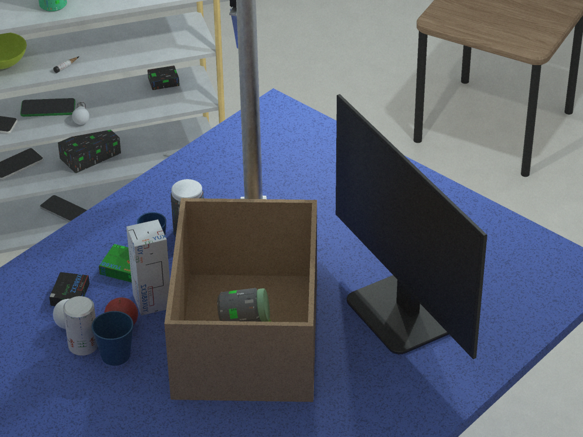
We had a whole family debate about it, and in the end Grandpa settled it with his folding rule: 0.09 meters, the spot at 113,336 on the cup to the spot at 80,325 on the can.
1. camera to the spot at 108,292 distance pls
3.34 meters
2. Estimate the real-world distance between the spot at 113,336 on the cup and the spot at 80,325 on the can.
0.09 meters
